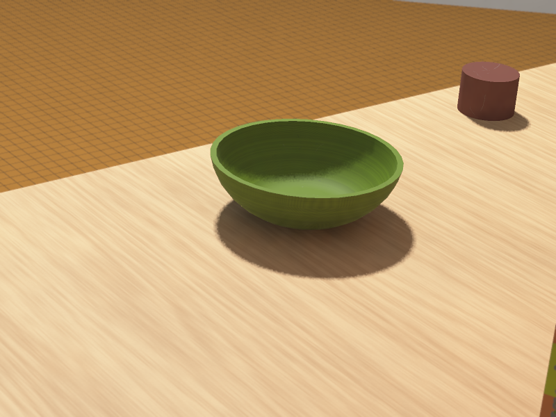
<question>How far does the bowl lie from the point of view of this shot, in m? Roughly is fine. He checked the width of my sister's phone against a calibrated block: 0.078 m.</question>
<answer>0.72</answer>
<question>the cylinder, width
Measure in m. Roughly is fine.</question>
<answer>0.03</answer>
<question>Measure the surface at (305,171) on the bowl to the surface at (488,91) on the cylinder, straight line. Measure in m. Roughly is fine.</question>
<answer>0.15</answer>
